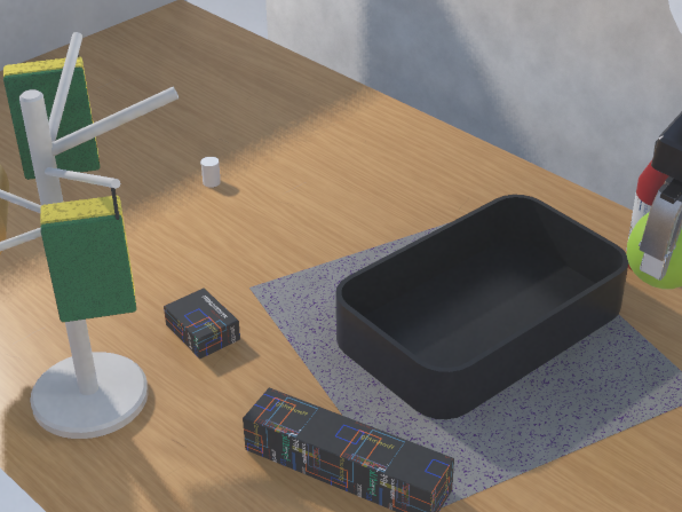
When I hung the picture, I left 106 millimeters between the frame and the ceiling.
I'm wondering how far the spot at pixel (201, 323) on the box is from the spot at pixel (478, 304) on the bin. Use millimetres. roughly 289 millimeters
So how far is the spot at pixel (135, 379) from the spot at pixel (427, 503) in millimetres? roughly 319 millimeters
